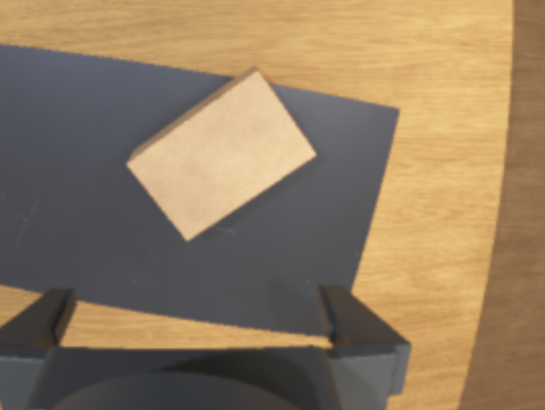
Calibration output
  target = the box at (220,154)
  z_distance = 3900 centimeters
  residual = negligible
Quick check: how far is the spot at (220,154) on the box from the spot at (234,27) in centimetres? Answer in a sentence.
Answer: That's roughly 10.1 centimeters.
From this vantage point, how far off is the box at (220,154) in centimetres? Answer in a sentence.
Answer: Roughly 38.5 centimeters. The 3900 centimeters figure must have the wrong number or unit.
